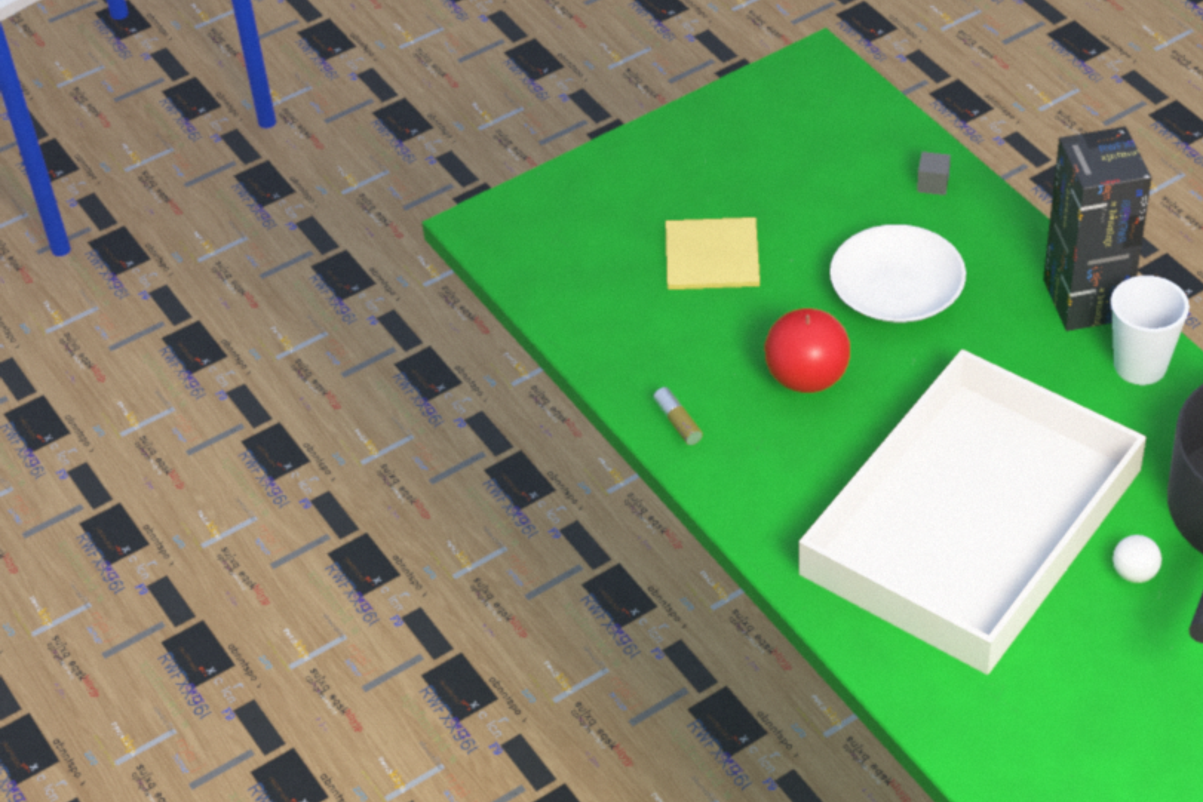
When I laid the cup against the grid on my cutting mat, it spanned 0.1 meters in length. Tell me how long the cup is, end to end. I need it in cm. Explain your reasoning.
Actual size ≈ 10.0 cm, as given
No estimate is needed, so the answer is 10.0 cm.
